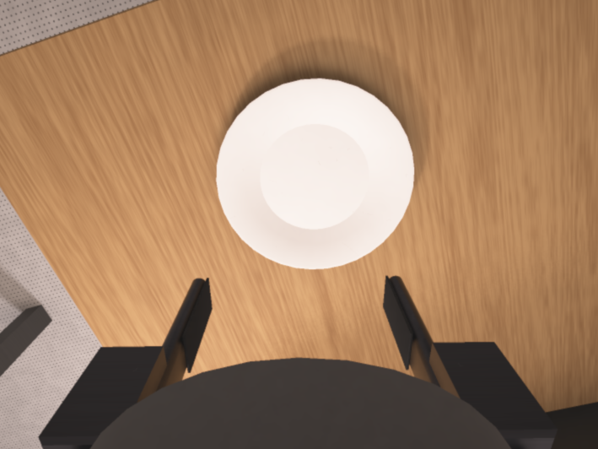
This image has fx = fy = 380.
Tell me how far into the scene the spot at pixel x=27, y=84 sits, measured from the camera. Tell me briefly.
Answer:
Depth: 40.8 centimetres.
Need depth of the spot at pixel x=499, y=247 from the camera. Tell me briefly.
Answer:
49.1 centimetres.
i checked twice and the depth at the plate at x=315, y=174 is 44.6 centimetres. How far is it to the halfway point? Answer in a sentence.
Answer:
That comes to 22.3 centimetres.
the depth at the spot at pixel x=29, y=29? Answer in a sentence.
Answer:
The depth is 118.2 centimetres.
